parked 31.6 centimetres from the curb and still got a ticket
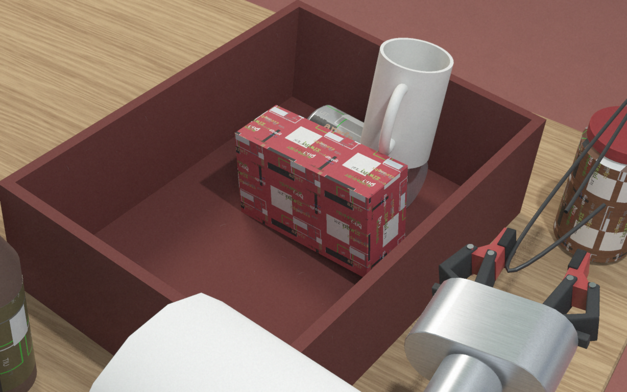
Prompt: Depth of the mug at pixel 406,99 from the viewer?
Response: 94.2 centimetres

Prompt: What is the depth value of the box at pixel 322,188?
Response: 93.2 centimetres

